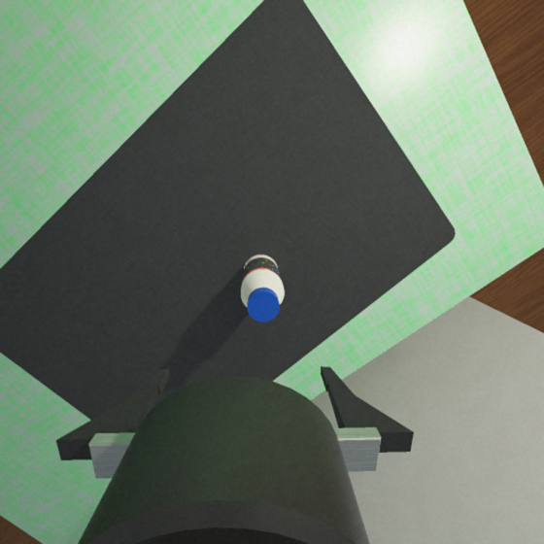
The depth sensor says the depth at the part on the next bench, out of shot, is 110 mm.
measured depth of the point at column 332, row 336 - 416 mm
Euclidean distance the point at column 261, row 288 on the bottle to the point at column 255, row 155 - 170 mm
